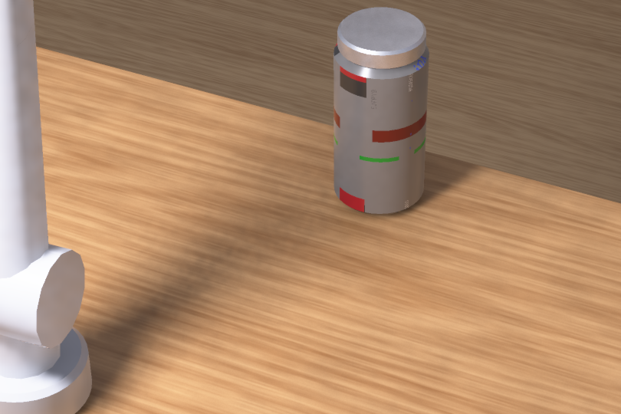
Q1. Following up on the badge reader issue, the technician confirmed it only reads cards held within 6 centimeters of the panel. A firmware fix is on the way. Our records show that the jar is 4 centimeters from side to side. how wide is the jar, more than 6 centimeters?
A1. No

